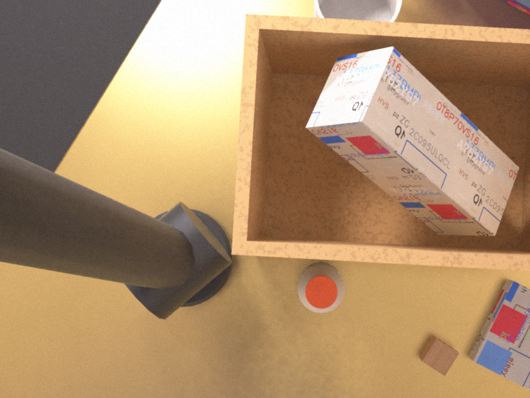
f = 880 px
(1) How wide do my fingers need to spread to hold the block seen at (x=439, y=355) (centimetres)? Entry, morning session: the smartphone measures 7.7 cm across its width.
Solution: 3.2
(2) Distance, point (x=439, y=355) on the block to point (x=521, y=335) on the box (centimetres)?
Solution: 8.8
